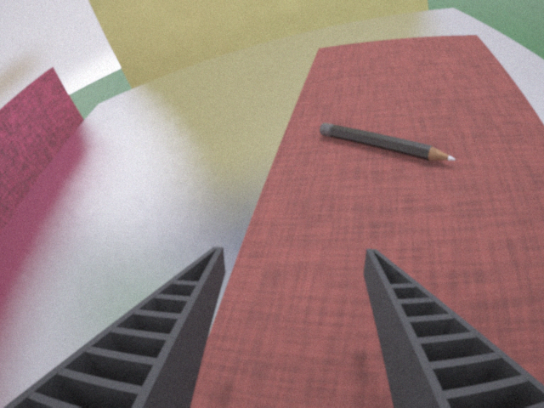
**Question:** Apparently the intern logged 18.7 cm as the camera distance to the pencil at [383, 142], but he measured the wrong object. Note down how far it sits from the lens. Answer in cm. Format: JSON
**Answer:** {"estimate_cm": 21.3}

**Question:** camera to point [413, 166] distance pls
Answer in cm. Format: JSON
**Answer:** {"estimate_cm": 19.9}

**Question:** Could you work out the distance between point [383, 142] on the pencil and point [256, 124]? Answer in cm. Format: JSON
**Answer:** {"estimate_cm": 12.8}

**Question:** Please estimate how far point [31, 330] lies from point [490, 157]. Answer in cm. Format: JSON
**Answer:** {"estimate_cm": 34.8}

